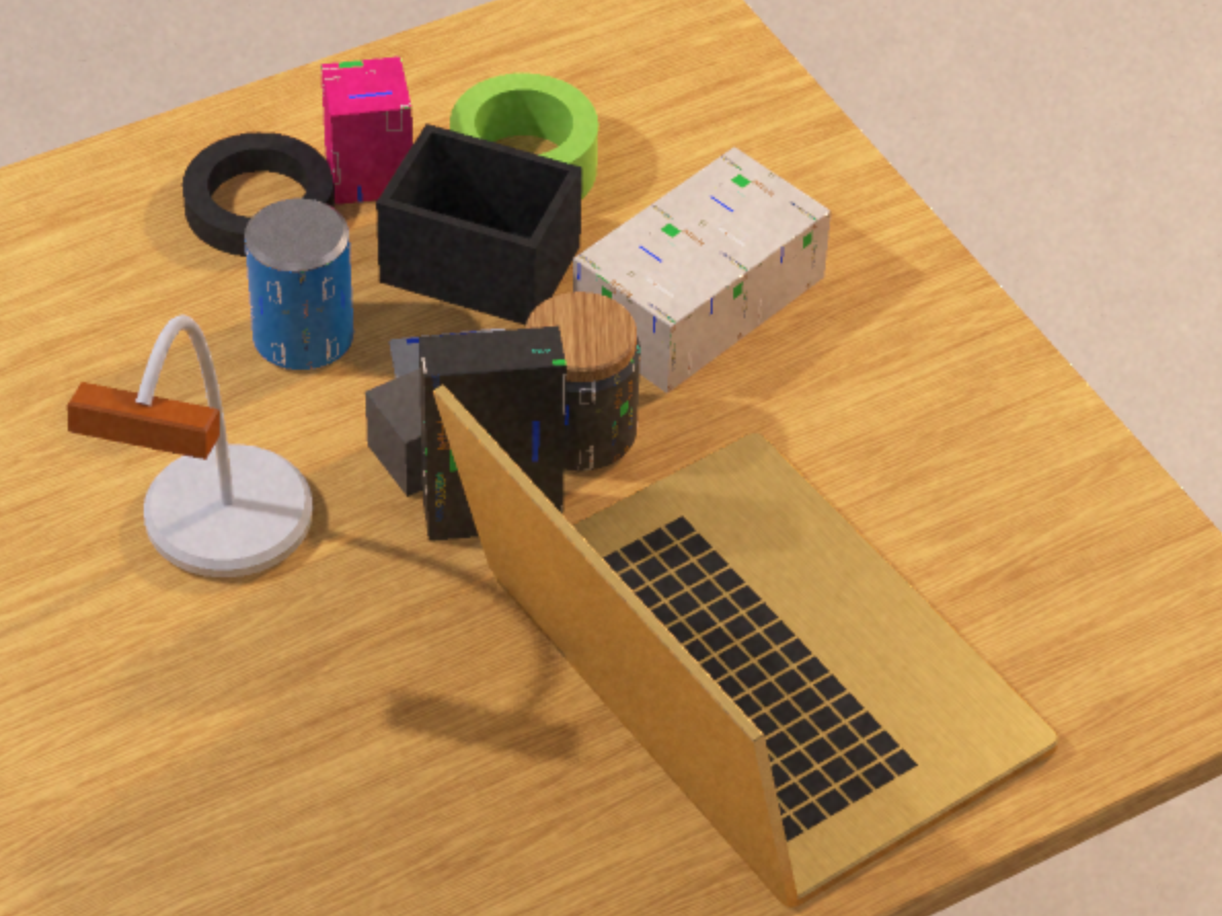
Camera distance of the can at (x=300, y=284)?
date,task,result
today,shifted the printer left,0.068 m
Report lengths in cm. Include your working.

Real span ≈ 12.5 cm
Edge pixels: (293, 199), (307, 369)
Span in the image = sqrt((307 - 293)^2 + (369 - 199)^2) = 171 px
Focal length ≈ 3250 px
Distance = focal length * real span / span in the image = 3250 * 12.5 / 171 = 237.6 cm
